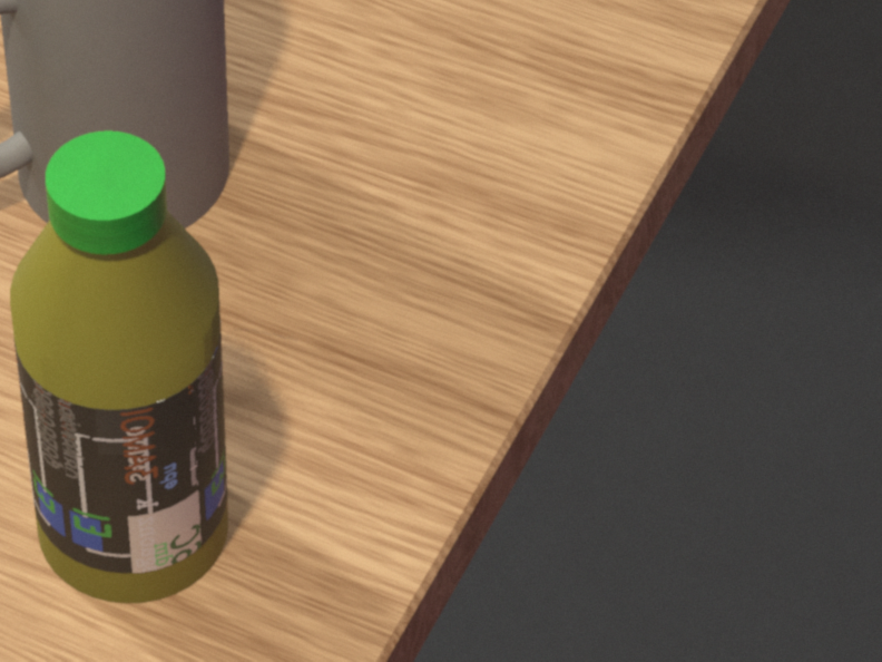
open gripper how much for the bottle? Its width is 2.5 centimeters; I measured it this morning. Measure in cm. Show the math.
Actual size = 2.5 cm (as stated)
No estimate is needed, so the answer is 2.5 cm.
